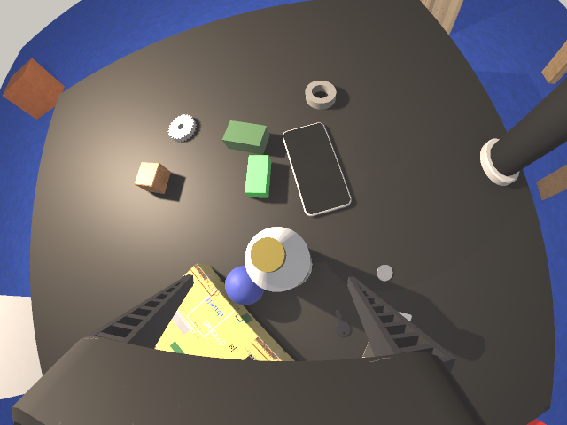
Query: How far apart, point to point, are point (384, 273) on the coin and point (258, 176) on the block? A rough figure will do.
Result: 0.24 m
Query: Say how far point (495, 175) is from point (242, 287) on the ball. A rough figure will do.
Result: 0.46 m
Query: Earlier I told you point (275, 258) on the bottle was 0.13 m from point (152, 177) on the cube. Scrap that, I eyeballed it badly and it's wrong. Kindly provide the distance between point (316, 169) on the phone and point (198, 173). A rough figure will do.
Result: 0.21 m
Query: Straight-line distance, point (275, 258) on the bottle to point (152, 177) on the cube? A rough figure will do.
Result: 0.3 m
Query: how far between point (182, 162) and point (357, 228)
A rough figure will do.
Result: 0.33 m
